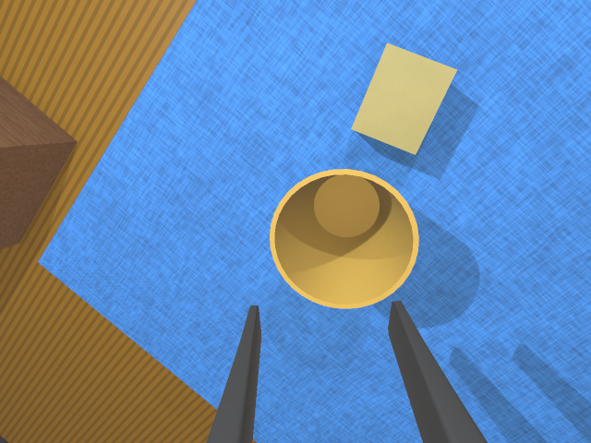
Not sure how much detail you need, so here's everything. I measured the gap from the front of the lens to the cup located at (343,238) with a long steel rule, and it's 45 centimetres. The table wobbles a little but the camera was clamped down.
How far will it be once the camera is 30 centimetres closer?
15 centimetres

